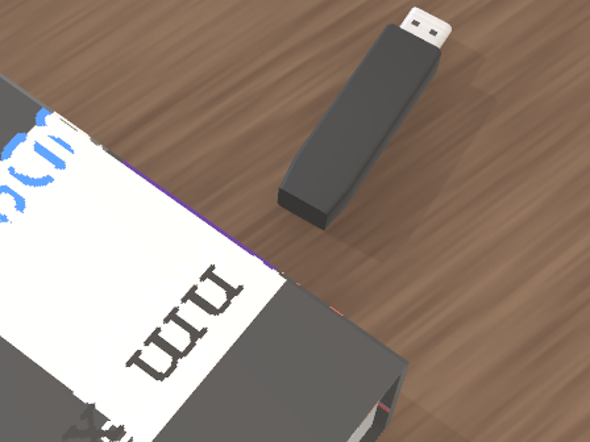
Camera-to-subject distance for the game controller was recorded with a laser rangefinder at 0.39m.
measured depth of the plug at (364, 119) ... 0.27m
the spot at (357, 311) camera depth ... 0.26m
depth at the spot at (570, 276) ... 0.27m
